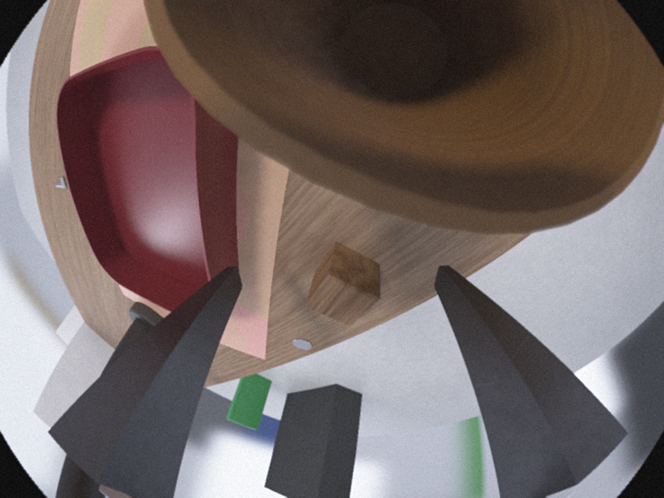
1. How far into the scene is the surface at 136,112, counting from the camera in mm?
106
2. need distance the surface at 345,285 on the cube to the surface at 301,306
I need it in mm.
86
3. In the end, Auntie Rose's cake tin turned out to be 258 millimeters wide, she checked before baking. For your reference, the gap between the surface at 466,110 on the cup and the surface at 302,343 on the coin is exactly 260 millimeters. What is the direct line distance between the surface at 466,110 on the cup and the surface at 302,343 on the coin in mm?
260
